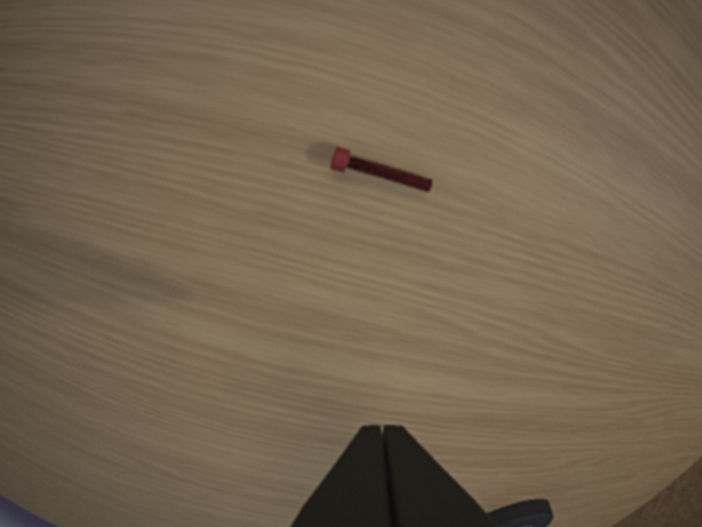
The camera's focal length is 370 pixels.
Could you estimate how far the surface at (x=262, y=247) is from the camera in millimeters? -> about 132 millimeters
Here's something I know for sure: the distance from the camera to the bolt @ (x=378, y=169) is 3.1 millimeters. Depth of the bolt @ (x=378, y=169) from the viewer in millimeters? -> 3.1 millimeters can't be right. It looks like about 113 millimeters.
